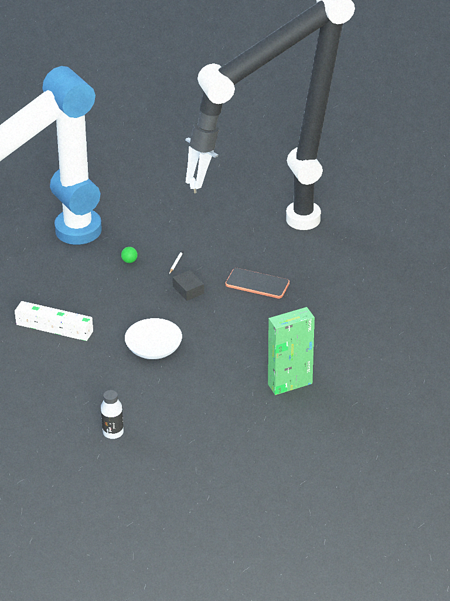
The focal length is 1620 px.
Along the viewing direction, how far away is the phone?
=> about 3.89 metres
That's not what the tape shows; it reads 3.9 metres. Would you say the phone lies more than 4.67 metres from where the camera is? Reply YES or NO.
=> NO
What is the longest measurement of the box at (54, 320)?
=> about 0.19 metres
